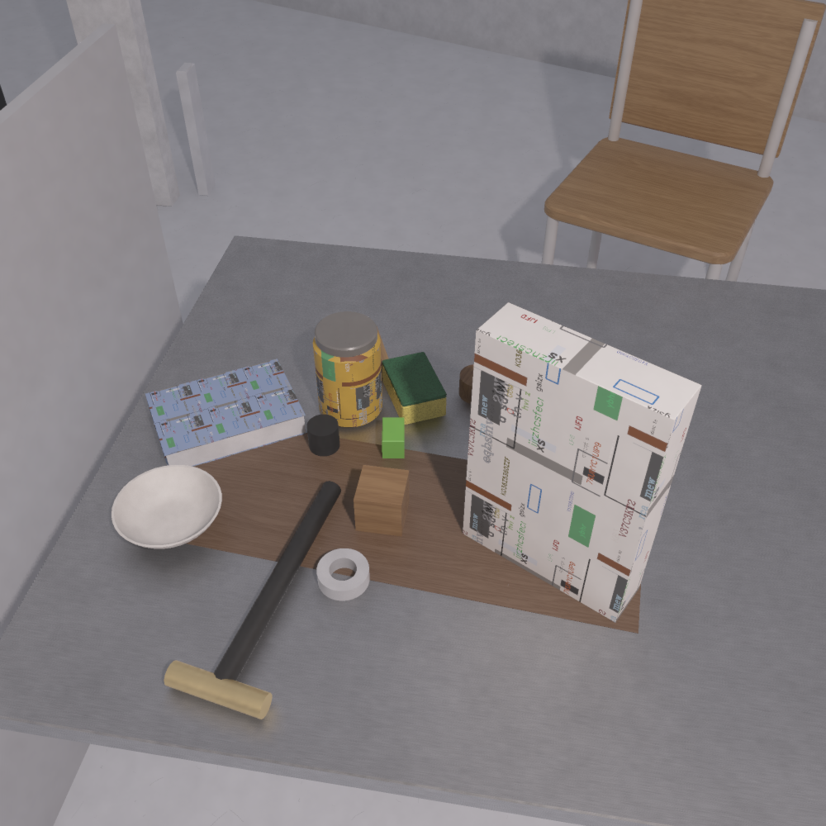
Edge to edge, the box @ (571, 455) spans 21.5cm.
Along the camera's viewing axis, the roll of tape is 97.8cm out.
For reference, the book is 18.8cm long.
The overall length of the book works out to 18.8cm.
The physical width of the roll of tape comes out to 5.8cm.
